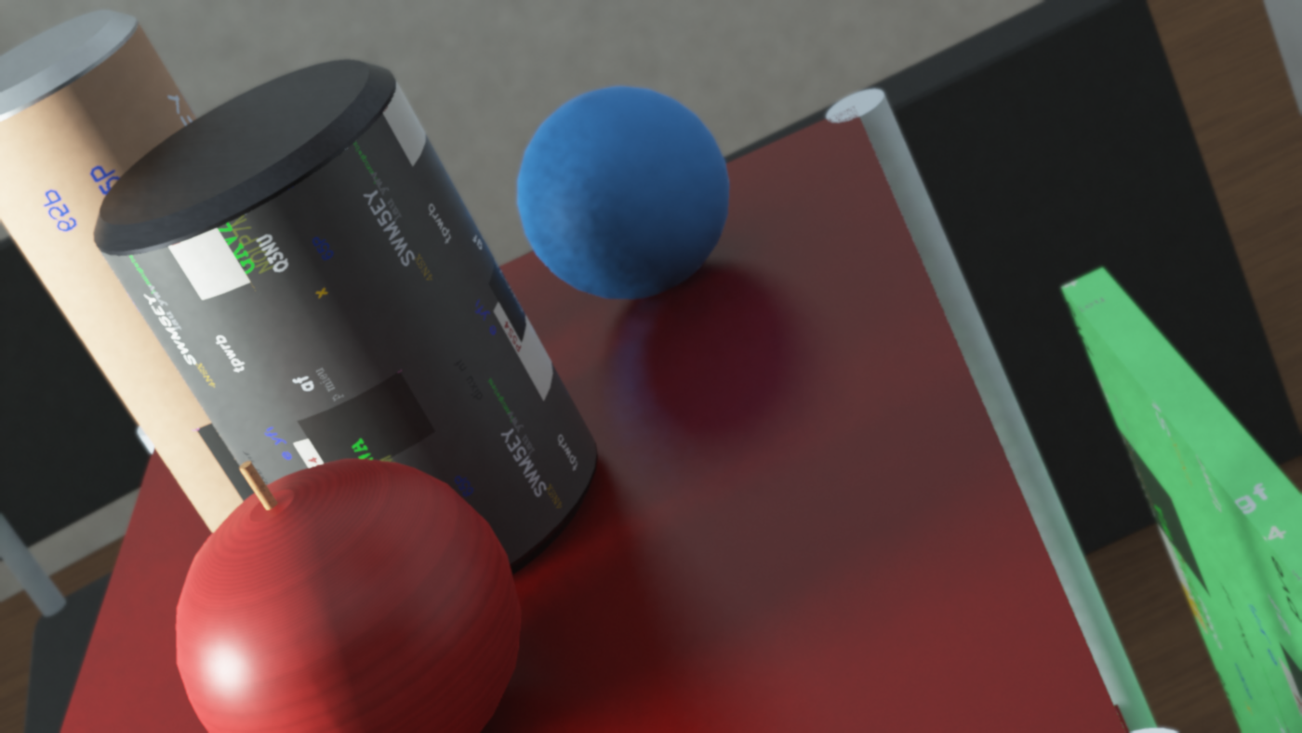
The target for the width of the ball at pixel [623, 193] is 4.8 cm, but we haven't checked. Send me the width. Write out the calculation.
Distance ≈ 52.9 cm
Edge pixels: (528, 240), (717, 145)
Apparent span = √((717 - 528)² + (240 - 145)²) = 212 px
Focal length ≈ 2030 px
True span = distance · apparent span / focal length = 52.9 · 212 / 2030 = 5.5 cm
